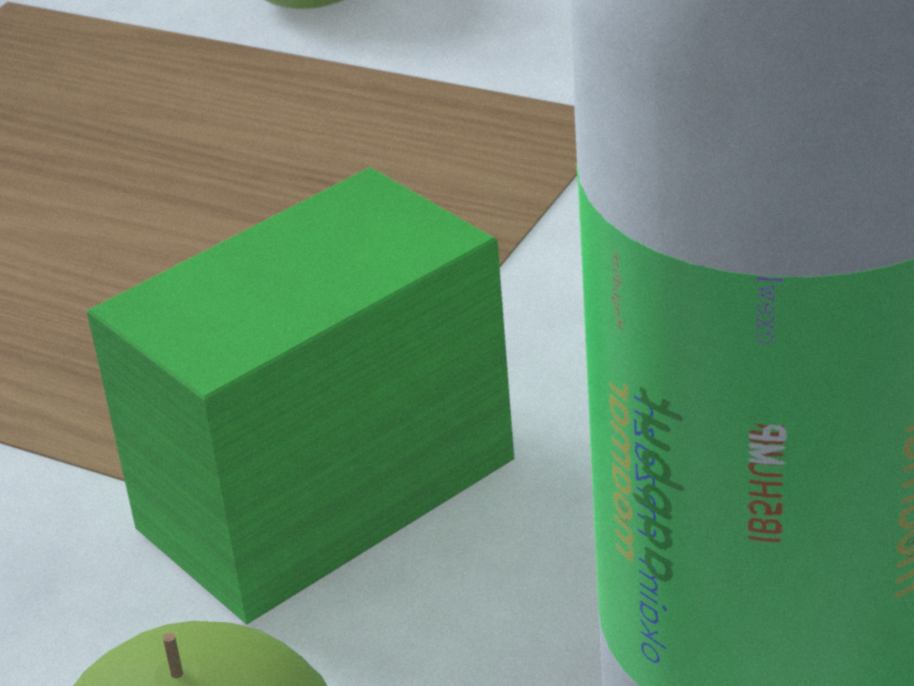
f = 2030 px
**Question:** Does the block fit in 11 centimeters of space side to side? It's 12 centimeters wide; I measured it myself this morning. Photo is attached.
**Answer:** No.

